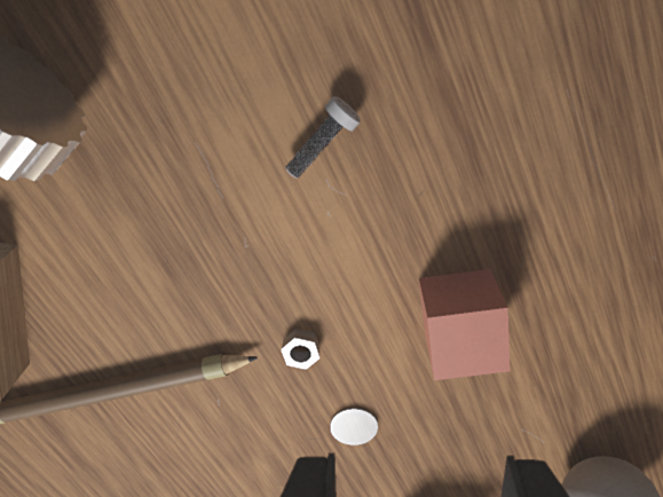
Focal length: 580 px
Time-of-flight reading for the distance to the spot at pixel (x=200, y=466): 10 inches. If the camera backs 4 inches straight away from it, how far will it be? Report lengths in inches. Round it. Going by the figure you gave, it's 14 inches.
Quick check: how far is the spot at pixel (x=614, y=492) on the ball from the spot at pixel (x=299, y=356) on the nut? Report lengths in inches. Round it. As the crow flies, the spot at pixel (x=614, y=492) on the ball to the spot at pixel (x=299, y=356) on the nut is 5 inches.
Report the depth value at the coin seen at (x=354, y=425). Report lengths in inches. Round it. The camera sees the coin seen at (x=354, y=425) at a depth of 9 inches.
